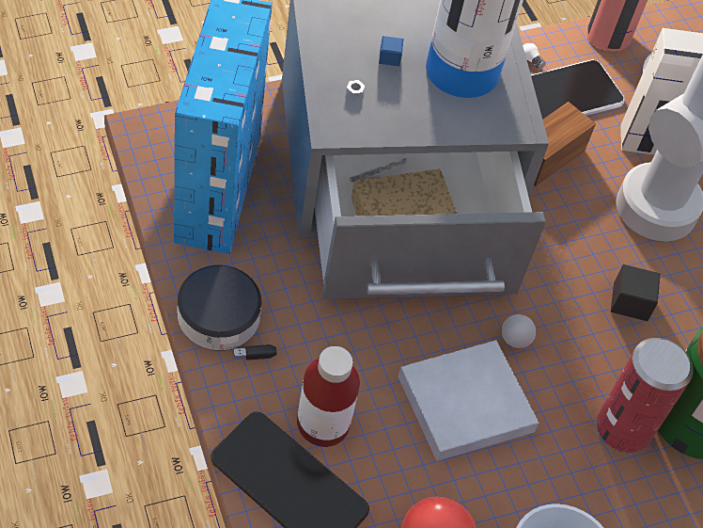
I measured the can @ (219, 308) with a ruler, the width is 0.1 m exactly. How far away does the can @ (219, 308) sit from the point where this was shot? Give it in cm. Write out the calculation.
Real size = 10.0 cm, as given
Opposite edges: (178, 308), (260, 308)
Apparent size = 260 - 178 = 82 px
Focal length ≈ 1300 px
Depth = focal length · real size / apparent size = 1300 · 10.0 / 82 = 158.5 cm
